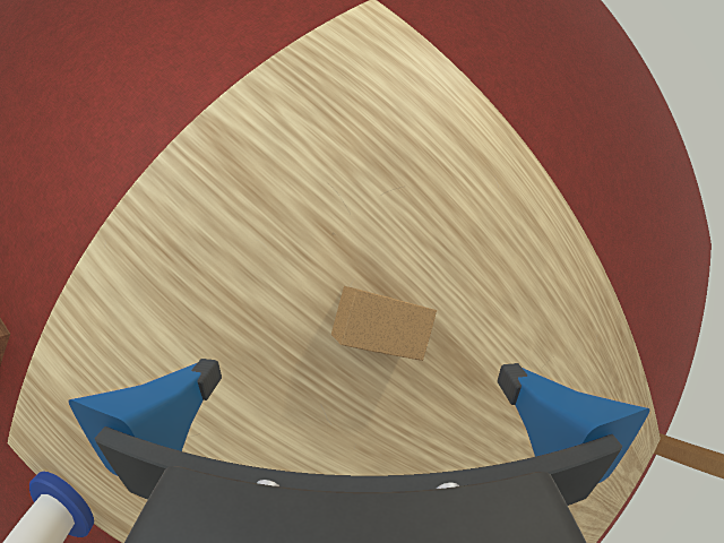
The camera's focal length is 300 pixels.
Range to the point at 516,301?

about 30.5 centimetres

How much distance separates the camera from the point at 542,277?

about 31.8 centimetres

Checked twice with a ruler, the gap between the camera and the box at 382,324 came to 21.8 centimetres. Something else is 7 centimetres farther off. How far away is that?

28.8 centimetres

